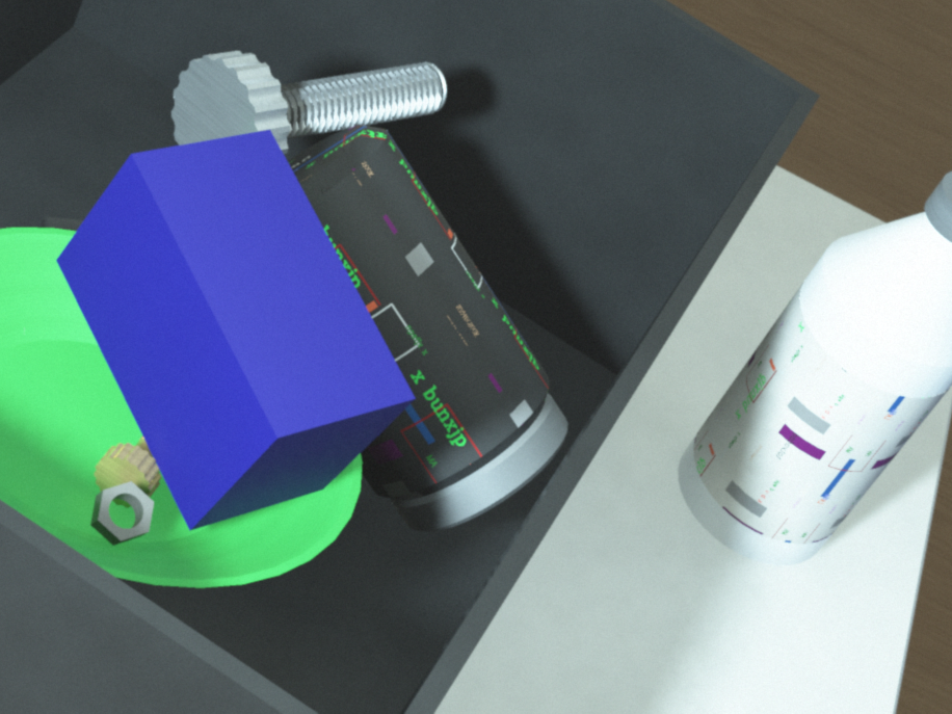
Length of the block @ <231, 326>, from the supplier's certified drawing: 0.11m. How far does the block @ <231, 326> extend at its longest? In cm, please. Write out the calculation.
Physical size ~ 11.0 cm (given)
So the length is 11.0 cm.
